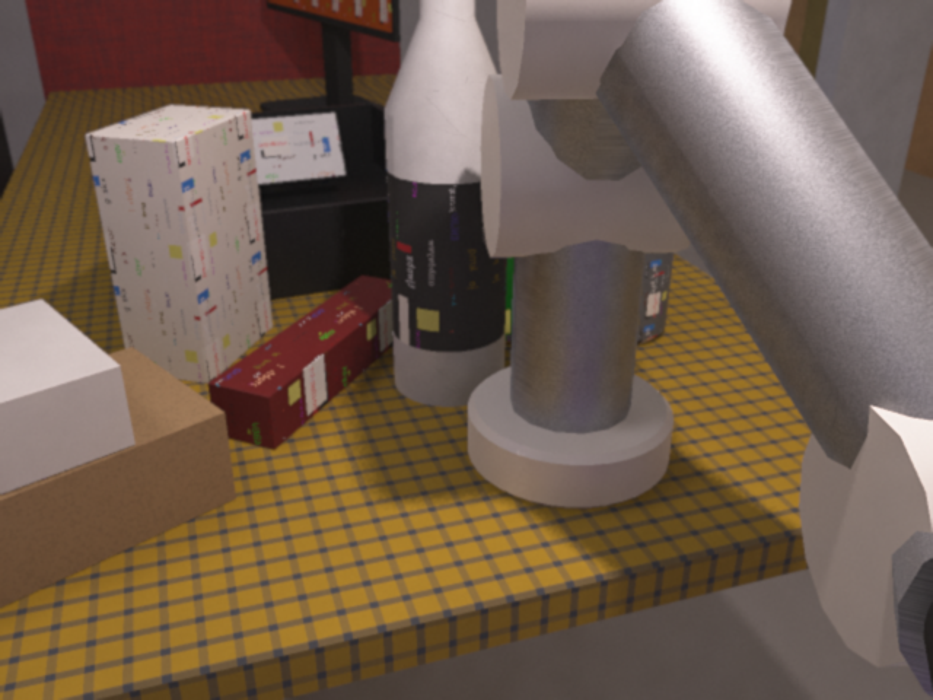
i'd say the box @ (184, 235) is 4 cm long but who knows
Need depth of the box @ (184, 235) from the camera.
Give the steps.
Physical size: about 18.9 cm
Opposite edges: (166, 107), (196, 381)
Size in the image = sqrt((196 - 166)^2 + (381 - 107)^2) = 276 px
Focal length: about 890 px
Distance from the camera = focal length * physical size / size in the image = 890 * 18.9 / 276 = 60.9 cm
